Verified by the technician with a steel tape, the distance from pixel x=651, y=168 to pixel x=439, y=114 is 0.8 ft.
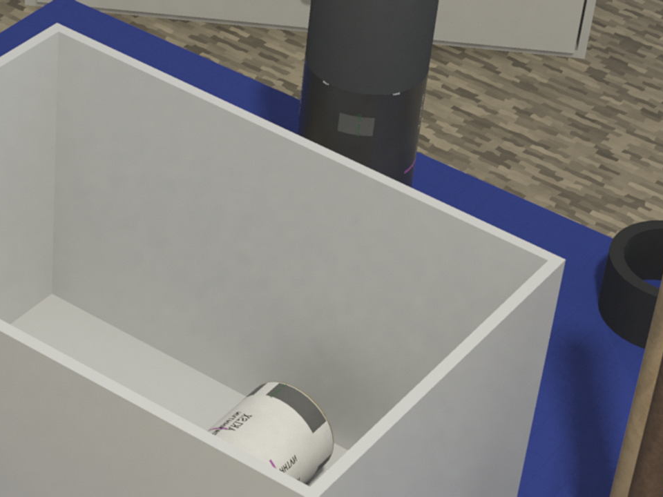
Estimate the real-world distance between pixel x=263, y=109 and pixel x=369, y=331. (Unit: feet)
Around 1.2 ft.
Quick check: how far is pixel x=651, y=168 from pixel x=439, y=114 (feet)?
0.8 ft.
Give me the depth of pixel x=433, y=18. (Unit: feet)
Around 4.1 ft.
